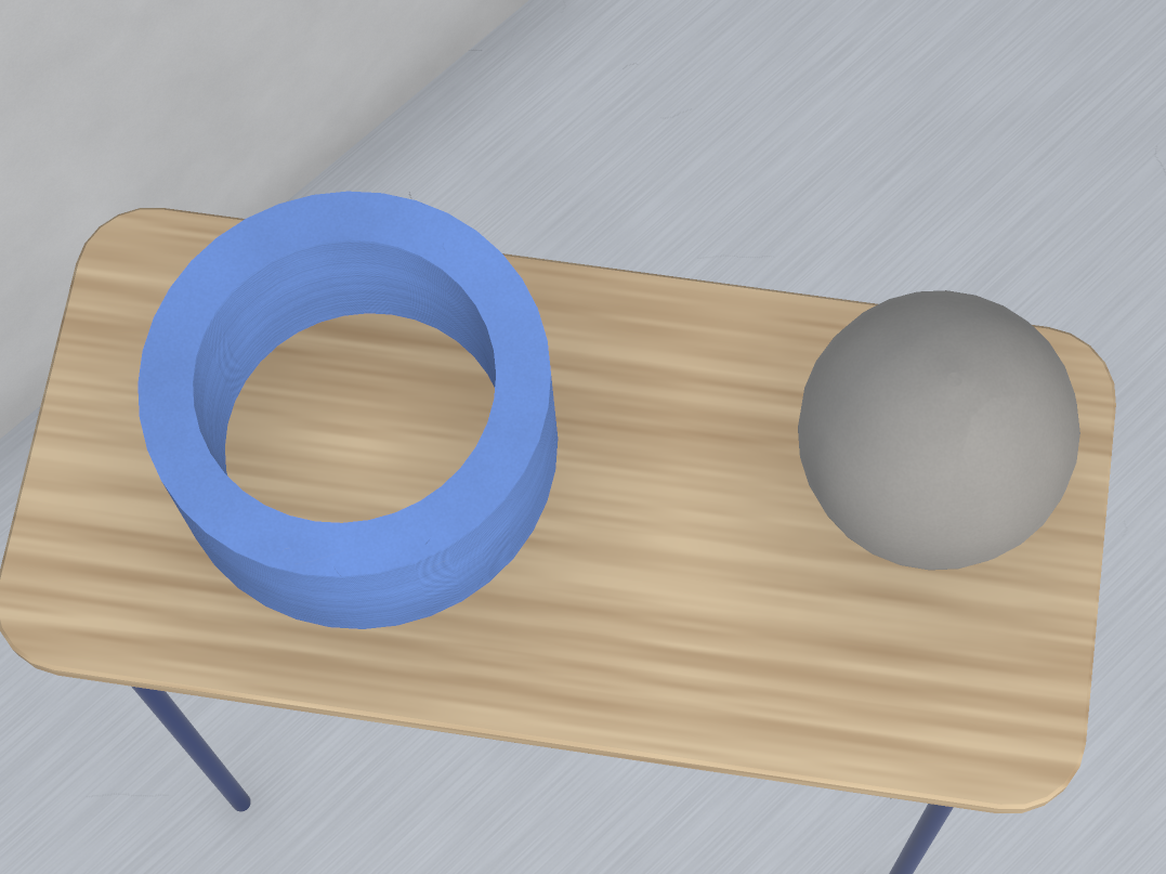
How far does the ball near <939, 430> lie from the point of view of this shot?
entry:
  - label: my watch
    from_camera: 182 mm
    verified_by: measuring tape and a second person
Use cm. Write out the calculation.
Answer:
True span ≈ 6.9 cm
Opposite edges: (801, 407), (1077, 453)
Apparent span = √((1077 − 801)² + (453 − 407)²) = 280 px
Focal length ≈ 2390 px
Distance from the camera = focal length × true span / apparent span = 2390 × 6.9 / 280 = 58.9 cm
